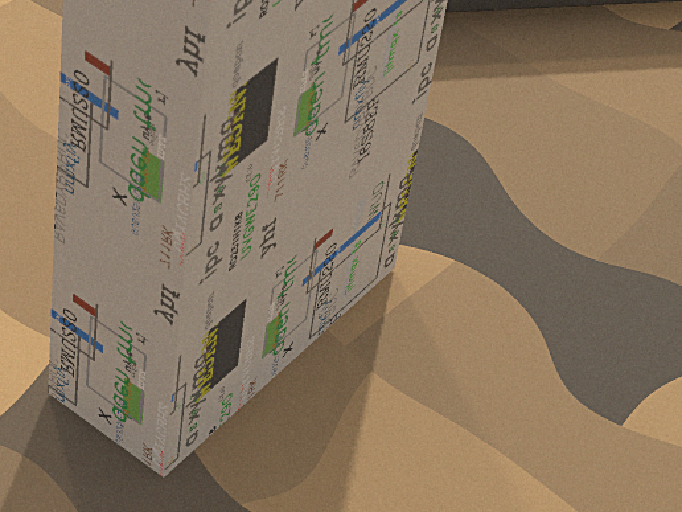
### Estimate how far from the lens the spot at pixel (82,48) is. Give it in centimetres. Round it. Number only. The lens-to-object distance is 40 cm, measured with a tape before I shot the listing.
40

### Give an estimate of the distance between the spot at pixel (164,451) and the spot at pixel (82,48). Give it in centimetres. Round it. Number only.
9

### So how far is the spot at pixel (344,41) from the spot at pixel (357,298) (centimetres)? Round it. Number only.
9

